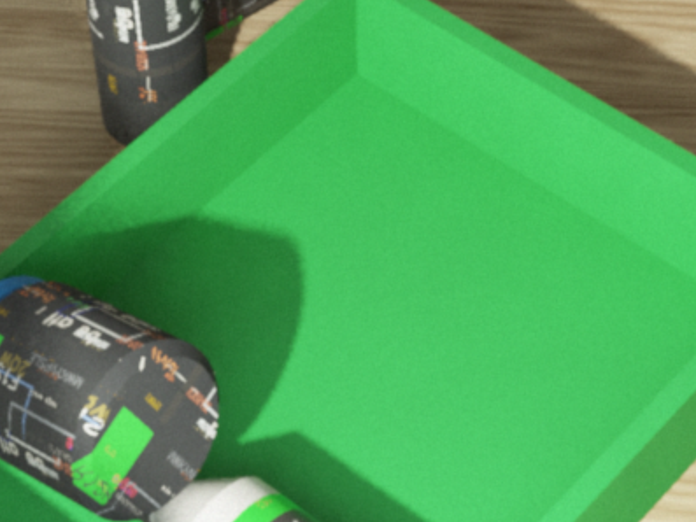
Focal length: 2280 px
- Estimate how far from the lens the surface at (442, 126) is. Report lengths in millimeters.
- It's 1233mm away.
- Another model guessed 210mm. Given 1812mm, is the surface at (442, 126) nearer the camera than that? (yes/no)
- yes
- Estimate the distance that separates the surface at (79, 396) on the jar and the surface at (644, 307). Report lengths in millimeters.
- My estimate is 328mm.
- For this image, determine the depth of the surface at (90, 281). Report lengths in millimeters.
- Roughly 1145mm from the viewpoint.
